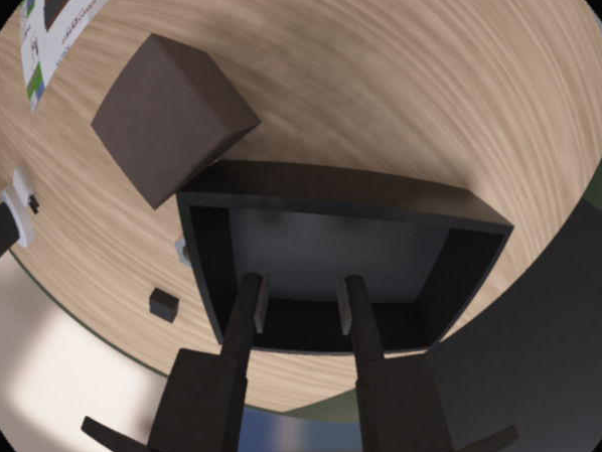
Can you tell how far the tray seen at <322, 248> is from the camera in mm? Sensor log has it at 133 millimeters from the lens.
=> 133 millimeters
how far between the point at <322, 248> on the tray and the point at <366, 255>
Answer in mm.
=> approximately 28 millimeters
